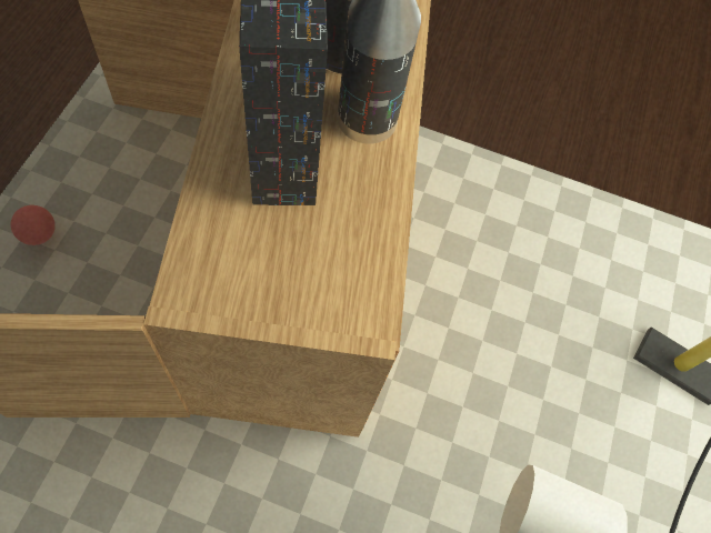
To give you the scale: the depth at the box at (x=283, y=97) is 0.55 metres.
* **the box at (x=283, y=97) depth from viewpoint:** 0.55 metres
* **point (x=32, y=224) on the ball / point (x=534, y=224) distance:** 0.803 metres
